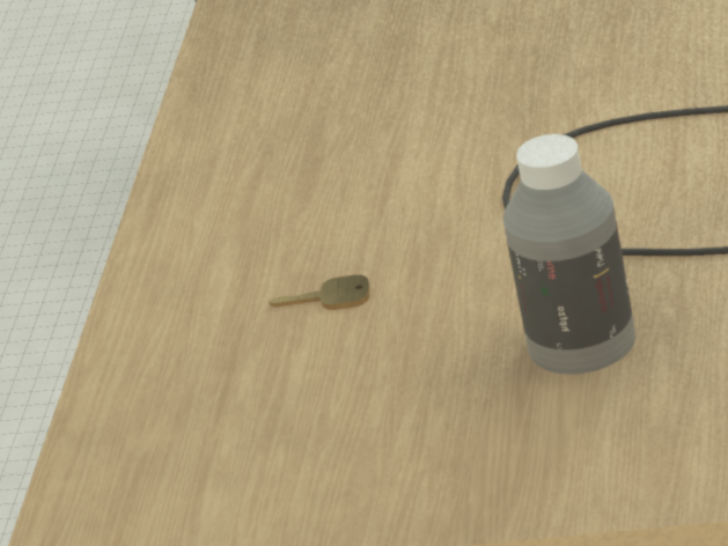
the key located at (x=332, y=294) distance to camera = 5.8 ft.
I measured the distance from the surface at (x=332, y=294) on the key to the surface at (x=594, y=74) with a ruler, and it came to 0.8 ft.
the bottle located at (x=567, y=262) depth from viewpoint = 5.4 ft.
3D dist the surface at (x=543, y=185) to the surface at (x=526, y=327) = 0.3 ft.
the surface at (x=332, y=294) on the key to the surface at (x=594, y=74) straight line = 0.8 ft.
